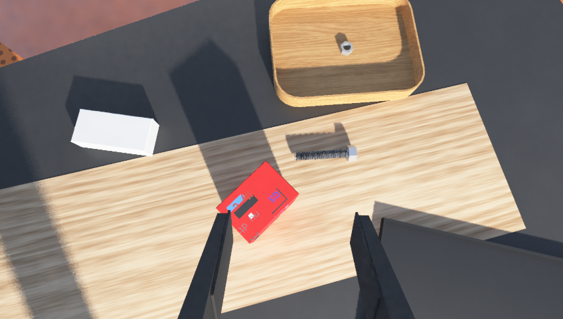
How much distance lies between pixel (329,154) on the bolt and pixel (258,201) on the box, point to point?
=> Roughly 13.3 cm
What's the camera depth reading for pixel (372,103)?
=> Roughly 45.3 cm
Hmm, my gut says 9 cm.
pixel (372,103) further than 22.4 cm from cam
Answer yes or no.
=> Yes
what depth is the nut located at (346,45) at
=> Roughly 46.4 cm
